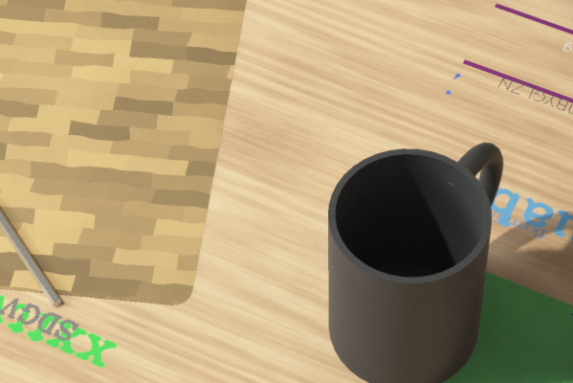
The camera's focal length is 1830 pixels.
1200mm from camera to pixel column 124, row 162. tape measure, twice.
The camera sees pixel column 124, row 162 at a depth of 1200mm.
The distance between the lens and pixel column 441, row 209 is 1085mm.
